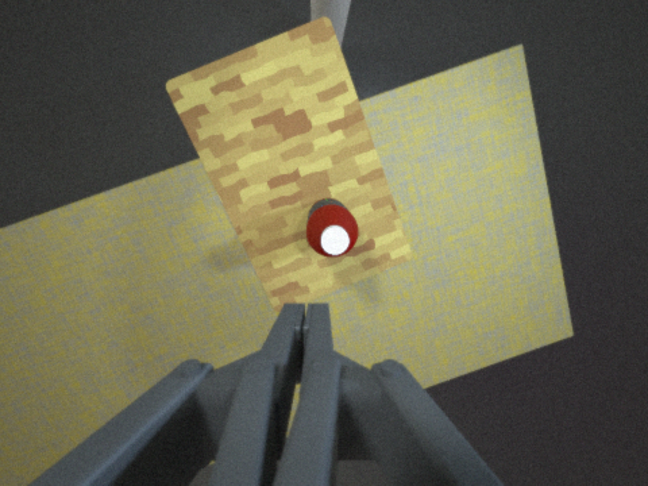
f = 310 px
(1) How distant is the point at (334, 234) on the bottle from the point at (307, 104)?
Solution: 9.3in
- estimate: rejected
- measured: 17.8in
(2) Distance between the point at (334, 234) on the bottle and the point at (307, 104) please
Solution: 17.8in
